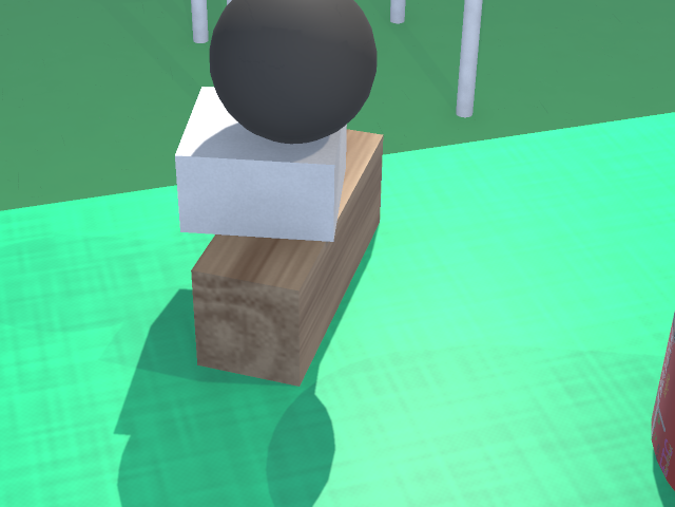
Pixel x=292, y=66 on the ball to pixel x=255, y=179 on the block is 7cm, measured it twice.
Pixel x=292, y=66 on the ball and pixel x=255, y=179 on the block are 7cm apart.
